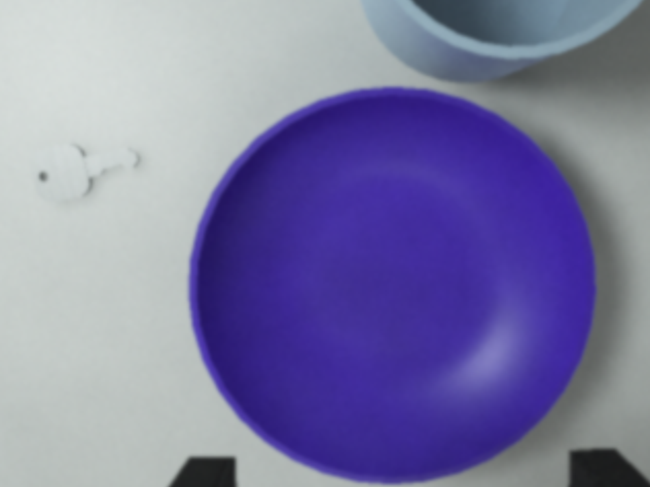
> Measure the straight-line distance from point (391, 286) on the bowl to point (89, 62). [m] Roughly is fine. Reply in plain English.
The straight-line distance between point (391, 286) on the bowl and point (89, 62) is 0.15 metres.
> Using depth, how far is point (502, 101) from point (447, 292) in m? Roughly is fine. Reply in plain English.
Taking depth into account, point (502, 101) and point (447, 292) are 0.08 metres apart.
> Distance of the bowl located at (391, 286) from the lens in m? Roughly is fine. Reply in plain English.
The bowl located at (391, 286) has a depth from the camera of 0.26 metres.
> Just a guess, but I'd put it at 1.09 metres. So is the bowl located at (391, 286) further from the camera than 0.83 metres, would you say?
No.
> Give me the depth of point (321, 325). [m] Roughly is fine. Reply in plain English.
The distance between the lens and point (321, 325) is 0.26 metres.
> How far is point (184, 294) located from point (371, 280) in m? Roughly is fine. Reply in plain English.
Going straight from point (184, 294) to point (371, 280) covers 0.08 metres.
